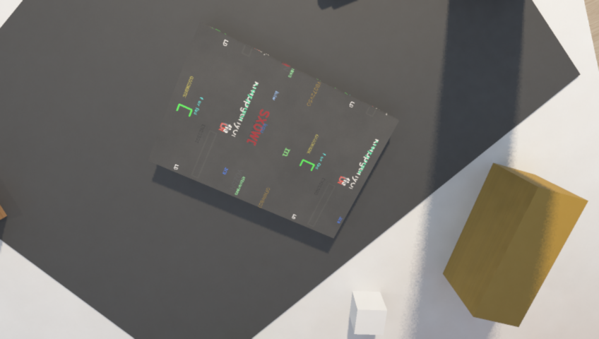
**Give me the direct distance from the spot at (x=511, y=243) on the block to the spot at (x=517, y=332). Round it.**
22cm.

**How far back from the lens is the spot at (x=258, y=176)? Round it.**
39cm.

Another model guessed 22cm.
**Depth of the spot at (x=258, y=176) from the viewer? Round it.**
39cm.

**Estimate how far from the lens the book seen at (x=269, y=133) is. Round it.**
37cm.

